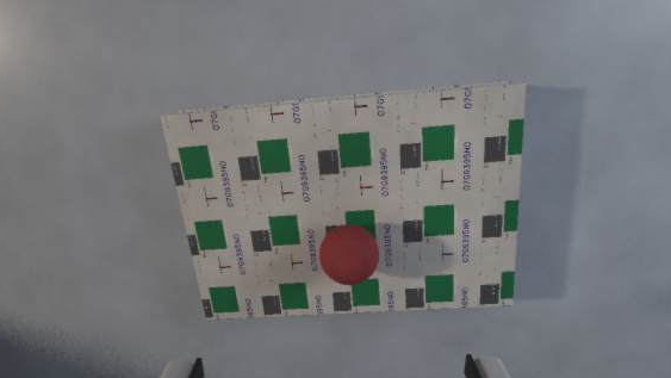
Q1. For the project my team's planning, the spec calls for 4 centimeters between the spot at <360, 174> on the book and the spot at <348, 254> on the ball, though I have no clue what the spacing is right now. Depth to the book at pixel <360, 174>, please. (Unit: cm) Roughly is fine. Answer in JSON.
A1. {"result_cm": 27}

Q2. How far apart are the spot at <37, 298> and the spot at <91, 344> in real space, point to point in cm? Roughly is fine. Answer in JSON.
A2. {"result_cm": 6}

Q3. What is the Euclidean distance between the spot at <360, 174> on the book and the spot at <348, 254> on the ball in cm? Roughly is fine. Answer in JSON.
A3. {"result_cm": 6}

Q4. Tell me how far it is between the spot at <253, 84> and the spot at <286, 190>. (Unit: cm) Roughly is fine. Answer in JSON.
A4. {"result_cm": 8}

